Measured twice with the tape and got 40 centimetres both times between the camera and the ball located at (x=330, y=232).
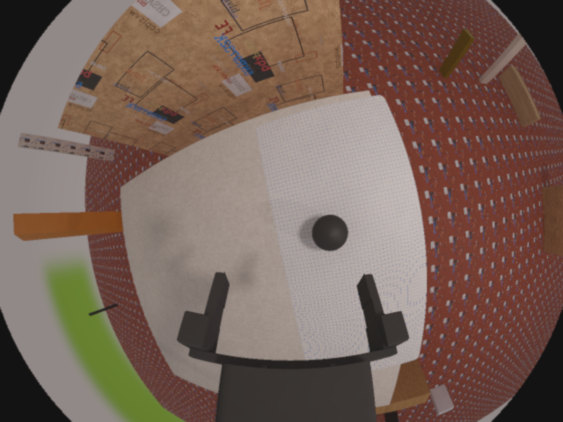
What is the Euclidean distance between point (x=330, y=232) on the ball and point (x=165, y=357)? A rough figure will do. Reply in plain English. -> In the real scene, point (x=330, y=232) on the ball and point (x=165, y=357) are separated by 129 centimetres, point to point.
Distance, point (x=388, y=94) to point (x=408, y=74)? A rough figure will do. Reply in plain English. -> Going straight from point (x=388, y=94) to point (x=408, y=74) covers 41 centimetres.
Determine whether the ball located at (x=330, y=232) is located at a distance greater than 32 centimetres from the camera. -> yes
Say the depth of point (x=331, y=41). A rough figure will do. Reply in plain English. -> Measured from the camera, point (x=331, y=41) is 49 centimetres away.
